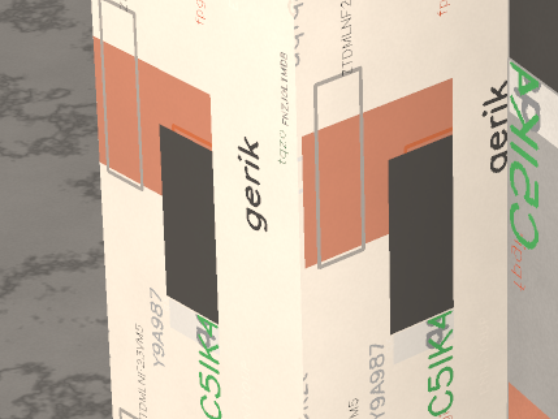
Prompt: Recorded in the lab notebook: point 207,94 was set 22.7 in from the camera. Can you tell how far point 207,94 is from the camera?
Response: 22.7 in

